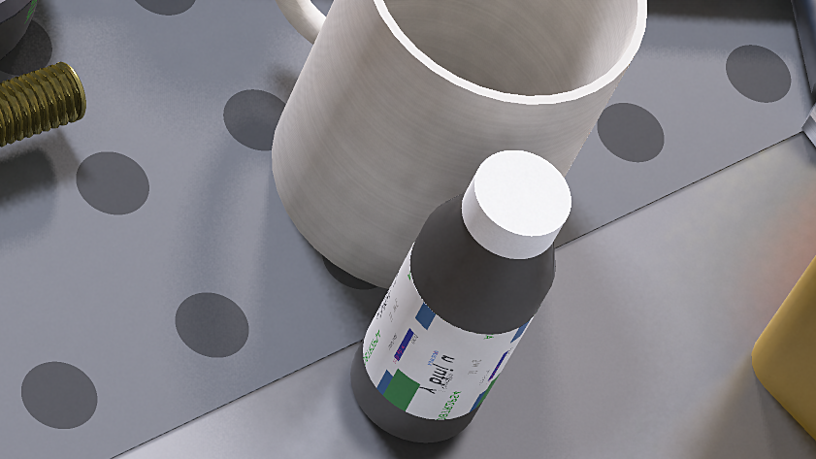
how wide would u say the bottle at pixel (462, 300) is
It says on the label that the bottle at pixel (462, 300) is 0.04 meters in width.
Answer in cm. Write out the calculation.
Actual span ≈ 4.0 cm (given)
Answer: 4.0 cm
